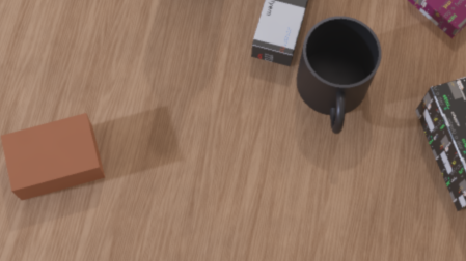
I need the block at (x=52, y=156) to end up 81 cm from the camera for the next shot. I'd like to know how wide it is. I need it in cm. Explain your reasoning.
Distance ≈ 85.4 cm
Opposite edges: (8, 168), (97, 145)
Span in the image = √((97 − 8)² + (168 − 145)²) = 92 px
Focal length ≈ 790 px
True span = distance × span in the image / focal length = 85.4 × 92 / 790 = 9.9 cm
